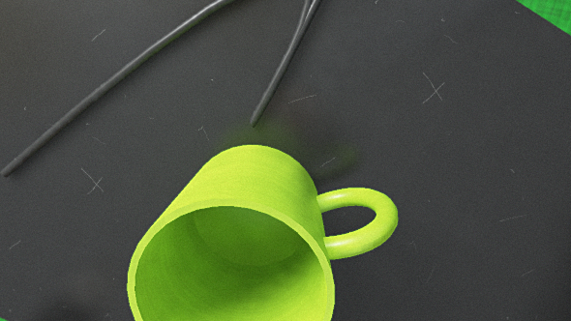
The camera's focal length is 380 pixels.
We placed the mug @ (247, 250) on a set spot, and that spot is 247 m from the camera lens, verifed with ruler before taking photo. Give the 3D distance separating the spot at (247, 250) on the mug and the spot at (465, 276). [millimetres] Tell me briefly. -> The distance is about 147 millimetres.
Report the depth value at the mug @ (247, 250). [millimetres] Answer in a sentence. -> Roughly 247 millimetres. The 247 m figure must have the wrong number or unit.
